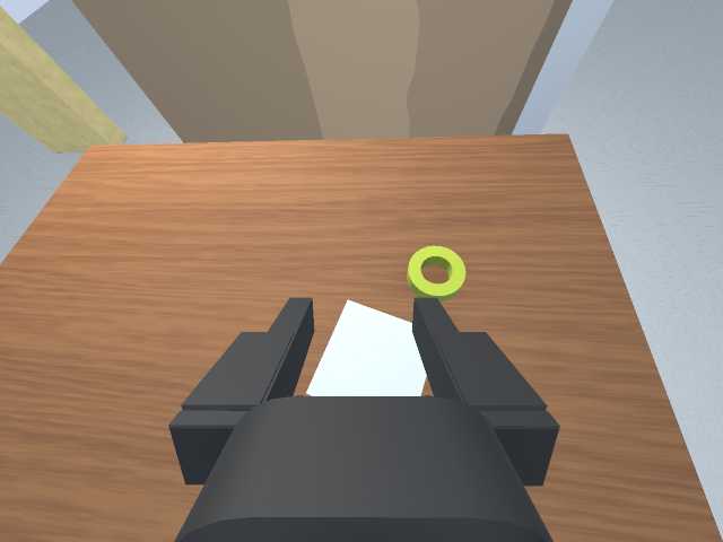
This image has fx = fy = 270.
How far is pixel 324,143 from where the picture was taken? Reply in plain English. Pixel 324,143 has a depth from the camera of 40.5 cm.
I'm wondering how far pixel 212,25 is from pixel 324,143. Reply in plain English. Between pixel 324,143 and pixel 212,25, the distance is 29.6 cm.
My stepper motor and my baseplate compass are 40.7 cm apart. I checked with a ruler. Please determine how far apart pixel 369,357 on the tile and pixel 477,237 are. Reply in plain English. The vector from pixel 369,357 on the tile to pixel 477,237 has a length of 18.2 cm.
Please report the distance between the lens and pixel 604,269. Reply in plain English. Pixel 604,269 has a depth from the camera of 27.9 cm.
